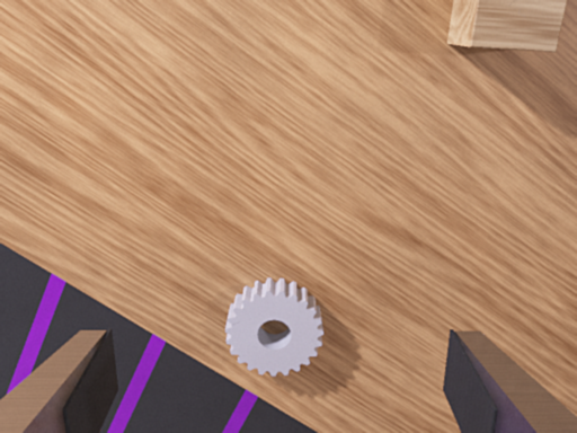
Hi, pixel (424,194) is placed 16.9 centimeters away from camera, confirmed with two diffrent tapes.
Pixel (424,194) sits 16.9 centimeters from the camera.
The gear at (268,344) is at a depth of 17.9 centimeters.
